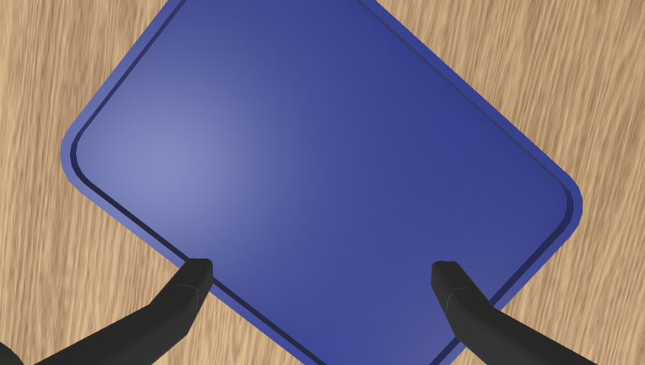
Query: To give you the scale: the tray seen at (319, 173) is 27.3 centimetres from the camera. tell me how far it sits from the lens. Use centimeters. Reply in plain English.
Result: It's 27.3 centimetres away.
